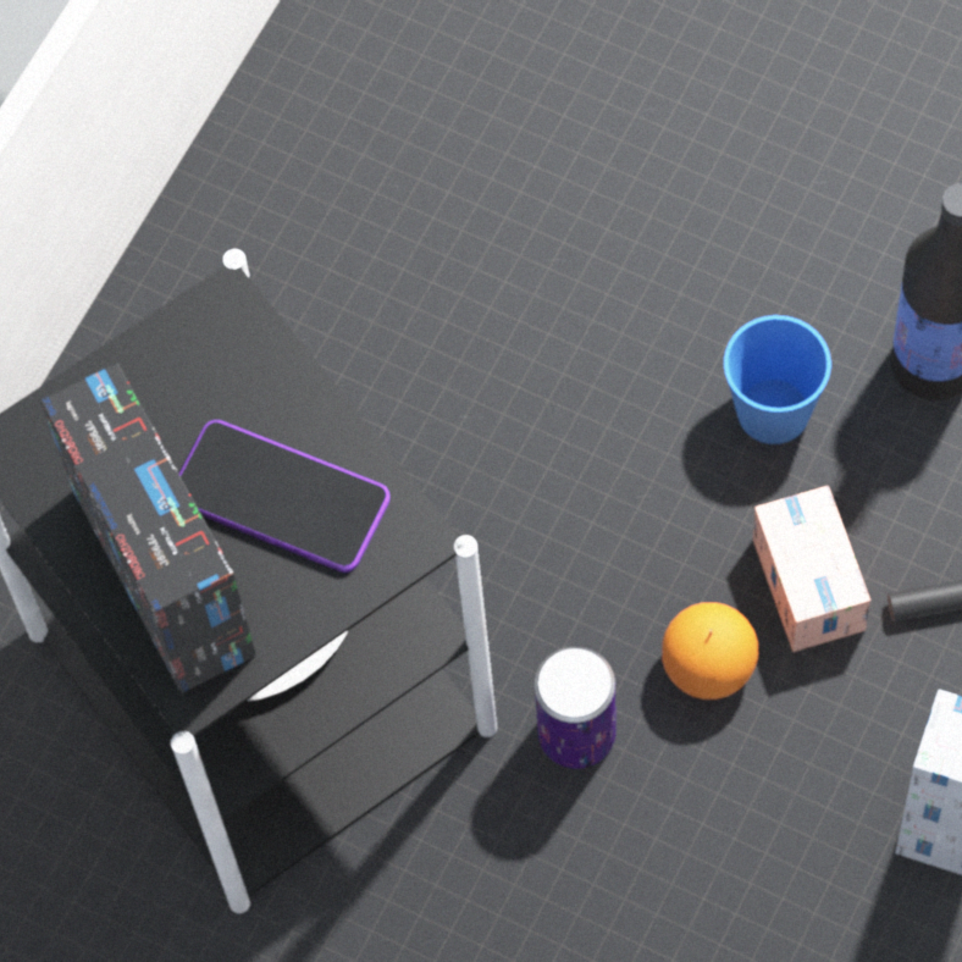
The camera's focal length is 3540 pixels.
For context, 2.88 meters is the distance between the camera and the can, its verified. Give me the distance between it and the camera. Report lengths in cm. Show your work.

Distance = 288.0 cm (your figure)
No estimate is needed, so the answer is 288.0 cm.
